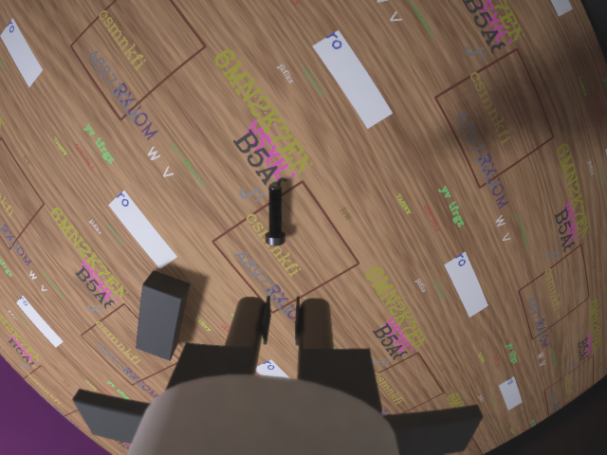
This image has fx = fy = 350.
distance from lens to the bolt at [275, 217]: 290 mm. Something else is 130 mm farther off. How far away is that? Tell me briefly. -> That comes to 420 mm.
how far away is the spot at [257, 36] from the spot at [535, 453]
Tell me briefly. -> A string stretched from the spot at [535, 453] to the spot at [257, 36] would measure 730 mm.
